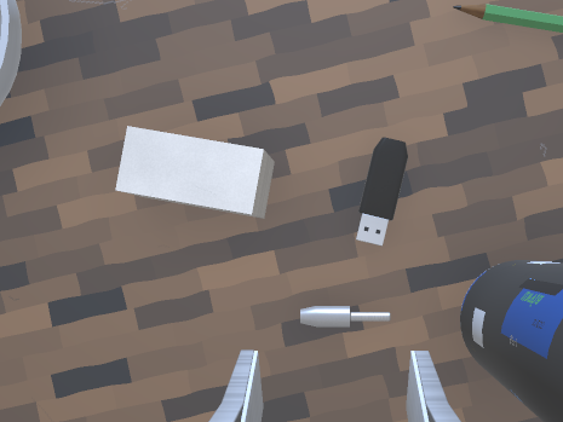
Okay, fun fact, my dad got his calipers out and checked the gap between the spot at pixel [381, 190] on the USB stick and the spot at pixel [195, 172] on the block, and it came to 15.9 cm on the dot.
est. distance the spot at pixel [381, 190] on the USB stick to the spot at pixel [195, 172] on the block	15.9 cm
